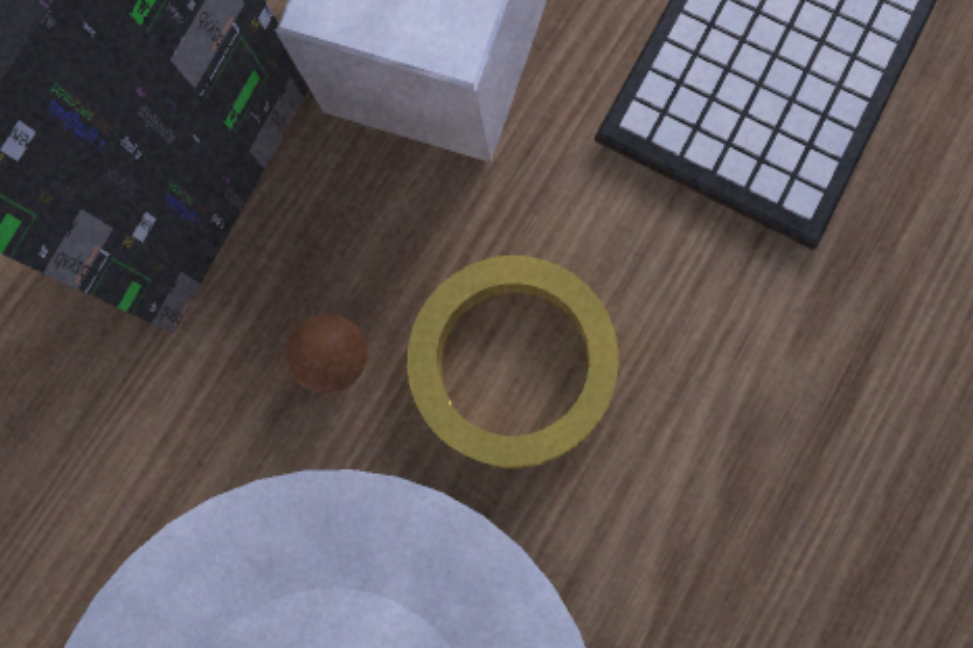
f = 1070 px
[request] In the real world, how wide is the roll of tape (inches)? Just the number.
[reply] 4
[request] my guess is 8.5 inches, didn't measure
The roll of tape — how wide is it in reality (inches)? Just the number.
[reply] 4
